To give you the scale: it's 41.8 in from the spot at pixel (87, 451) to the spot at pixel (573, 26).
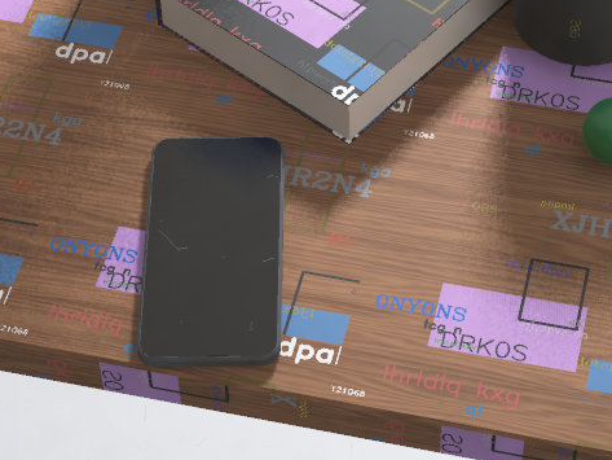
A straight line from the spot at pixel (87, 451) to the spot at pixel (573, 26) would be 41.8 in long.
